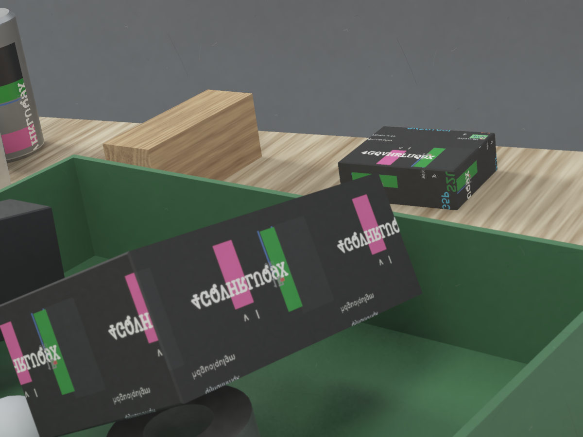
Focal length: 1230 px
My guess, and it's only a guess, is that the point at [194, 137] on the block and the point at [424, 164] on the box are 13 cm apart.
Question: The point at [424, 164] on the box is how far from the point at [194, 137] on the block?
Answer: The distance is about 17.9 cm.

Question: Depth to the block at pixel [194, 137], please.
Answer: That's 90.9 cm.

